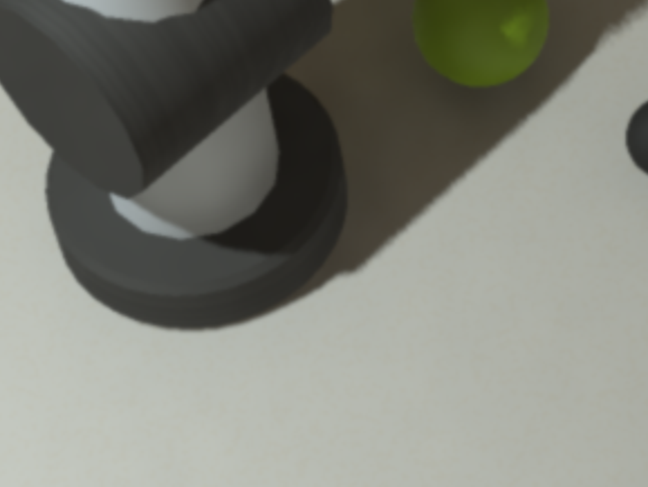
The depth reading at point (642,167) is 1.4 m.
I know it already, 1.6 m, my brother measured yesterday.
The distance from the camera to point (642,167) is 1.6 m.
